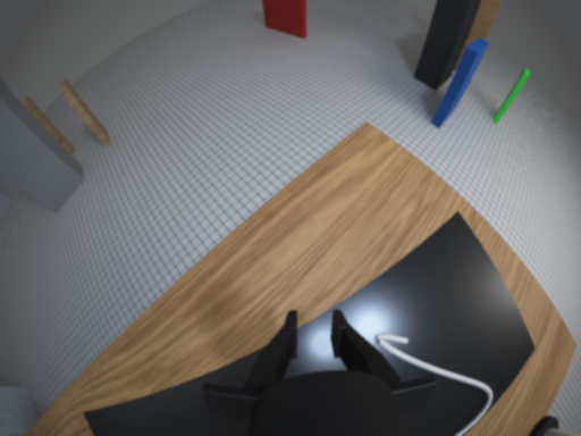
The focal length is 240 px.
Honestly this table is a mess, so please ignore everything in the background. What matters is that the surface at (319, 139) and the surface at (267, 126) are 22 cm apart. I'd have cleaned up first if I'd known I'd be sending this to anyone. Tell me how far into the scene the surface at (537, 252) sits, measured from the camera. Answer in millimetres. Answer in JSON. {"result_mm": 614}
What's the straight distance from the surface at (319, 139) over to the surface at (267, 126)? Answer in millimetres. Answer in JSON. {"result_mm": 220}
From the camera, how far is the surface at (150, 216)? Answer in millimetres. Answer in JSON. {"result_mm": 773}
